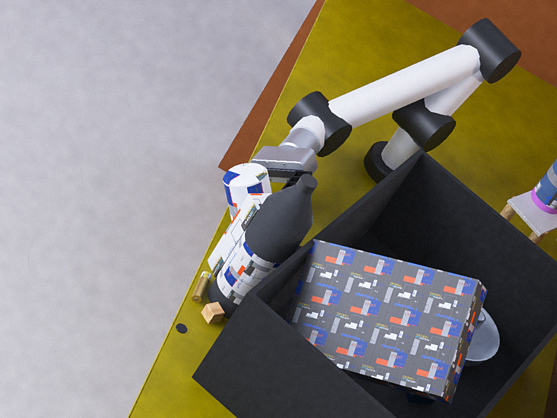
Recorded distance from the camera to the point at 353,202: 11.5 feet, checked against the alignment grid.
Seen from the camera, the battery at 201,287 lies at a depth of 10.2 feet.
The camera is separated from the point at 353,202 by 11.5 feet.
